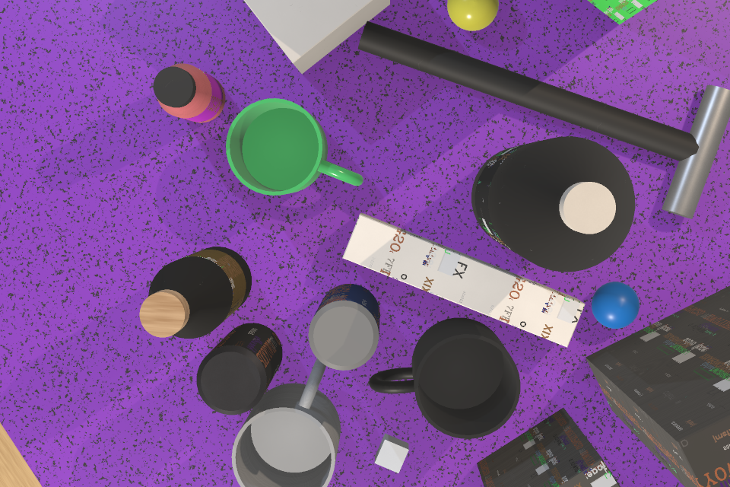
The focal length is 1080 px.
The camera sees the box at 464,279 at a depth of 89 centimetres.
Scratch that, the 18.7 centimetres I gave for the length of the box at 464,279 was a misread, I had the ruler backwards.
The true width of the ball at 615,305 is 3.8 centimetres.
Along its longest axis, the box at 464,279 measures 20 centimetres.
